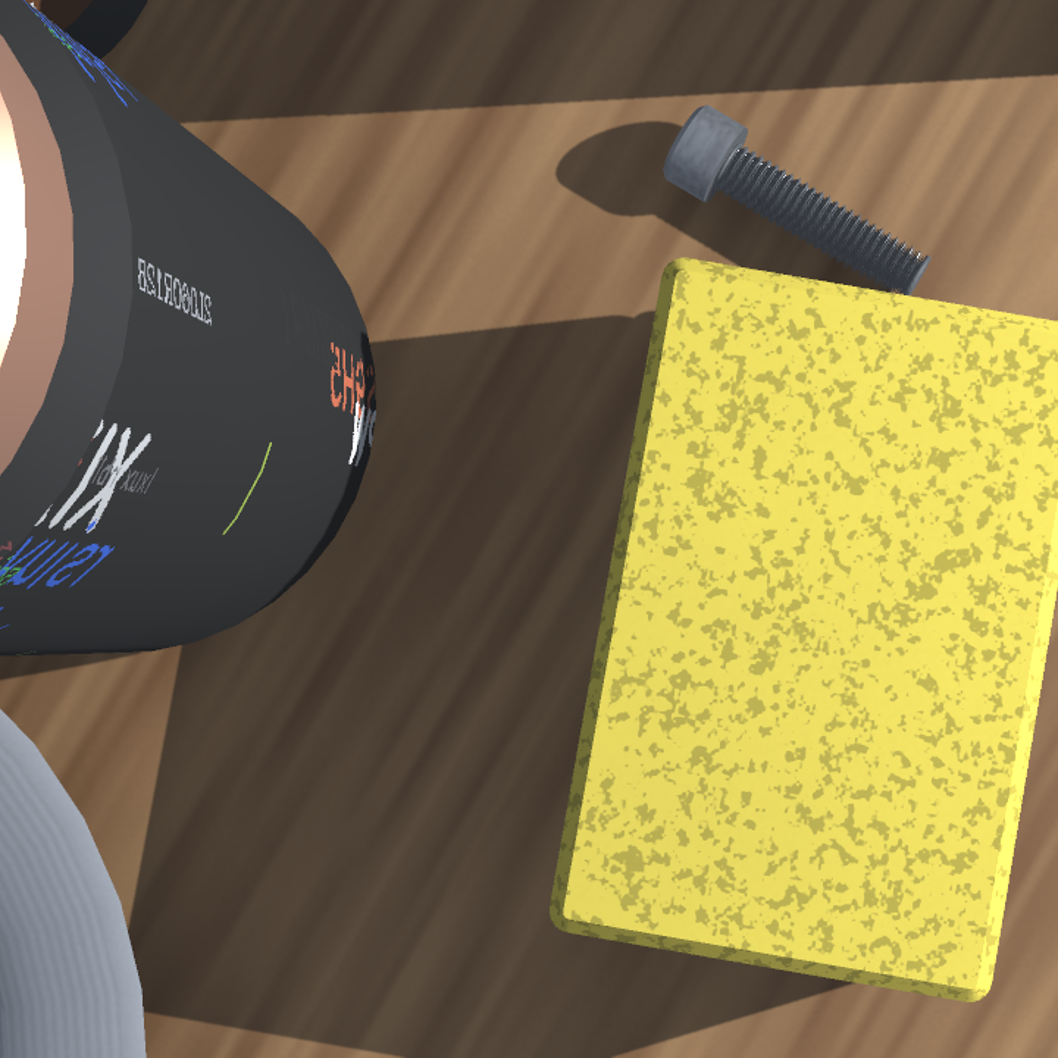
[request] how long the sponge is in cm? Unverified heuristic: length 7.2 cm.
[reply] 8.7
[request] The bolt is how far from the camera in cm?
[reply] 29
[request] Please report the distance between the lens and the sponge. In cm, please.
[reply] 25.6
